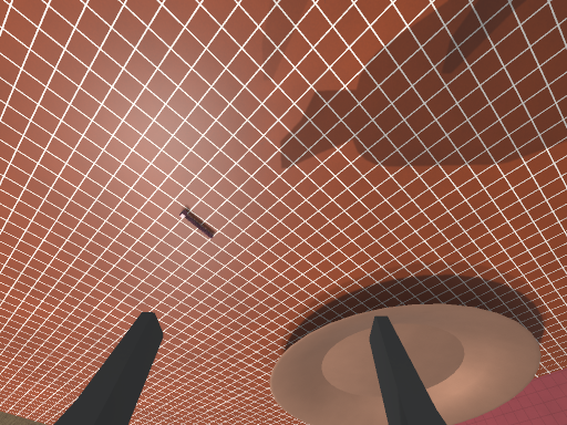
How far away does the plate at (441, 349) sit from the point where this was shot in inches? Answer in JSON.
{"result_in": 9.8}
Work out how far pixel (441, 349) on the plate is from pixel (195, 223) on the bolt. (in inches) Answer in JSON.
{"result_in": 9.3}
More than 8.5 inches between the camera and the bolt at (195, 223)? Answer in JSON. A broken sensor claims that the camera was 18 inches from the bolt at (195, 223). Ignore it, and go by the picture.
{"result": false}
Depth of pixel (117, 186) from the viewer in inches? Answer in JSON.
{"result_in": 6.5}
